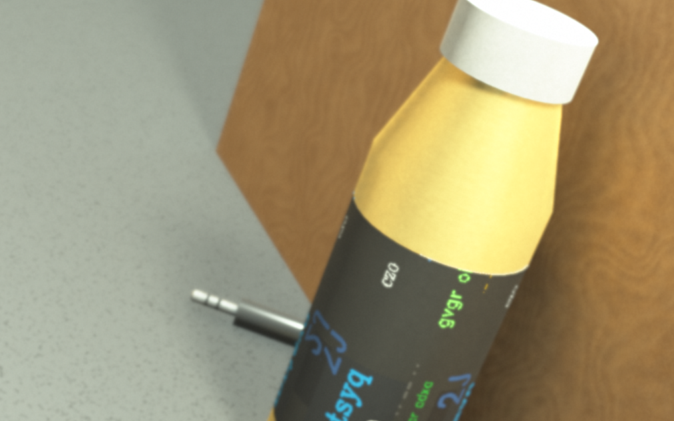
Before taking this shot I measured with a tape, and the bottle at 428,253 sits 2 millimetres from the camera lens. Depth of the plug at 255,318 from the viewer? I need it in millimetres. Around 343 millimetres
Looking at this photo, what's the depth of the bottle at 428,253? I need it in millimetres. I think there's been a mix-up: it looks like 250 millimetres, not 2 millimetres.
